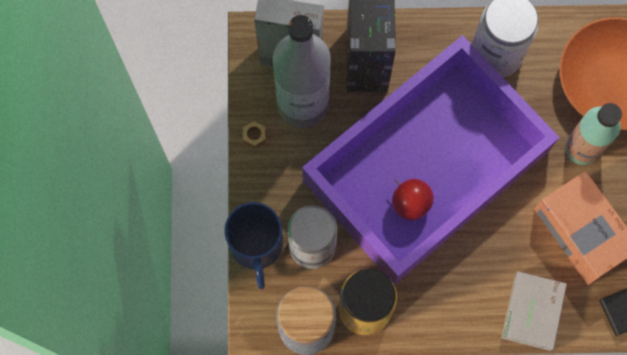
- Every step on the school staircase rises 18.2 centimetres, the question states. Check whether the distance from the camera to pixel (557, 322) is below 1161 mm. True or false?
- false
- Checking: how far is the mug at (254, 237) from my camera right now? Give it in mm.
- about 1647 mm
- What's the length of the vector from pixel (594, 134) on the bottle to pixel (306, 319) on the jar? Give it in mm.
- about 462 mm
